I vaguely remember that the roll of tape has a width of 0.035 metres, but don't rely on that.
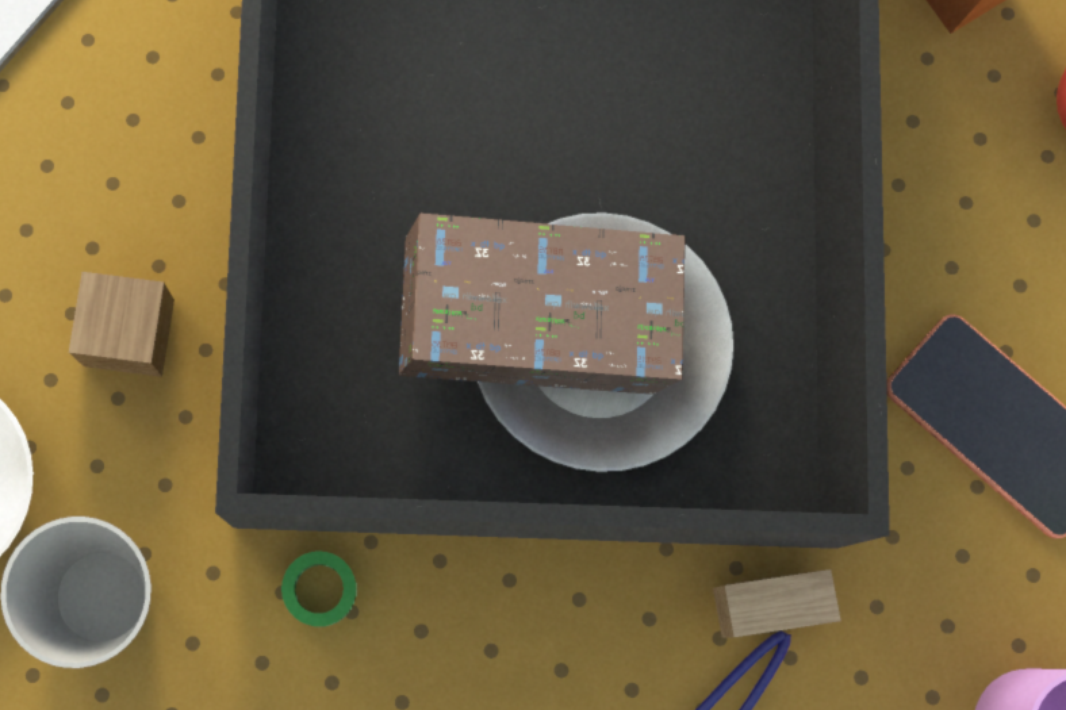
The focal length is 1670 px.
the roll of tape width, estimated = 0.048 metres
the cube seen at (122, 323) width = 0.061 metres
